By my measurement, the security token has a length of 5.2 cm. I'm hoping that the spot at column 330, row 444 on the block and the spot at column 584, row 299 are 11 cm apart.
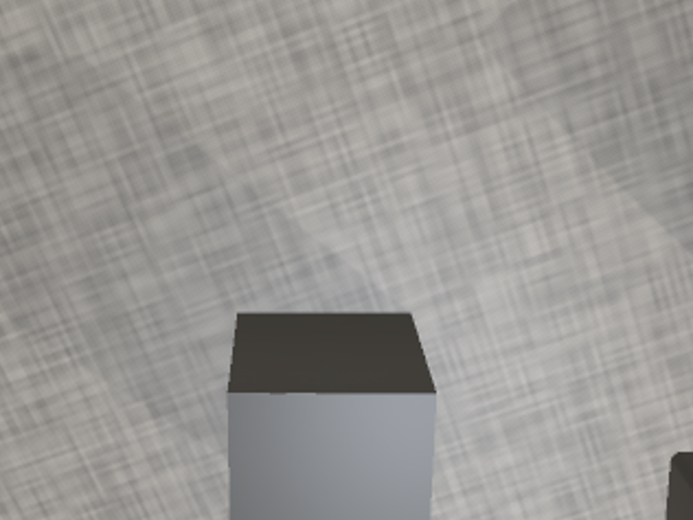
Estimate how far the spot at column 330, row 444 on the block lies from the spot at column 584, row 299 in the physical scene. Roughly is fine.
About 8 cm
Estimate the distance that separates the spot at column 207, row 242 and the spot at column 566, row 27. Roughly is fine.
About 10 cm
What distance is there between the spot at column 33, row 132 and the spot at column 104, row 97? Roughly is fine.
About 2 cm
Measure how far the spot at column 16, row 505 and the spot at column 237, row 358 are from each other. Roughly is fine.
About 9 cm
